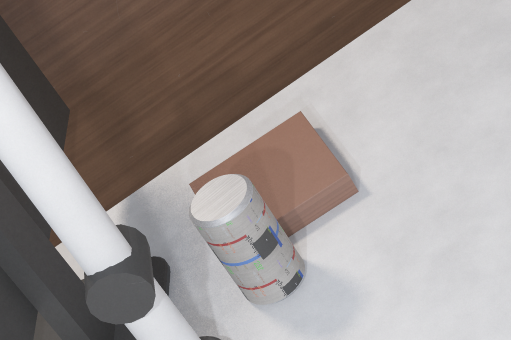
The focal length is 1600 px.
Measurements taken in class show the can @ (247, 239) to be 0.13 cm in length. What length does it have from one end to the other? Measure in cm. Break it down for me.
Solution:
0.13 cm can't be right, so I'll go by the picture.
Distance from the camera ≈ 149.7 cm
Edges: (208, 182), (285, 298)
Span in pixels = sqrt((285 - 208)^2 + (298 - 182)^2) = 139 px
True span = distance from the camera * span in pixels / focal length = 149.7 * 139 / 1600 = 13.0 cm
